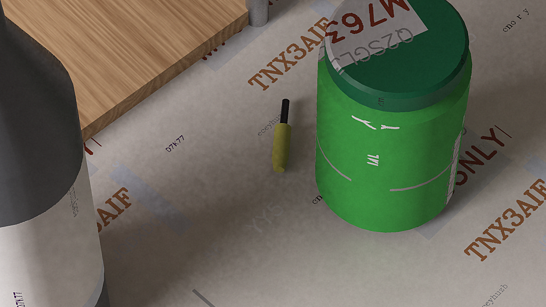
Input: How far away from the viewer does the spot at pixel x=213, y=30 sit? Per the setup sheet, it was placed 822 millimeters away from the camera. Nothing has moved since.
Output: 822 millimeters.
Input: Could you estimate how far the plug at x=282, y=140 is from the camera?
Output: 794 millimeters.
